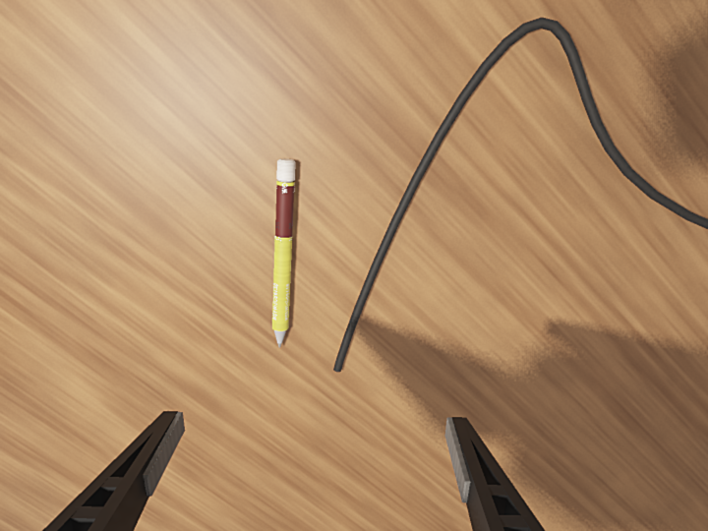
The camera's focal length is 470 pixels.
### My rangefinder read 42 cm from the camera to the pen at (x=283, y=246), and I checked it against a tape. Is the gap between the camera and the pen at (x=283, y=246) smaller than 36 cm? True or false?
False.

